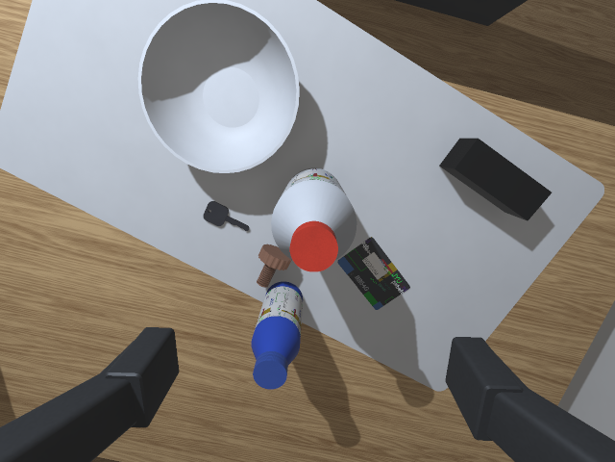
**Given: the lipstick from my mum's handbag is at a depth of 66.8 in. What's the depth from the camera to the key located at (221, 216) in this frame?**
Approximately 15.7 in

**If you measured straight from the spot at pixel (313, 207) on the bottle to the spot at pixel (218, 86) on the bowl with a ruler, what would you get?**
Approximately 8.5 in

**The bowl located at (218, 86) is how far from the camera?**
Approximately 14.2 in

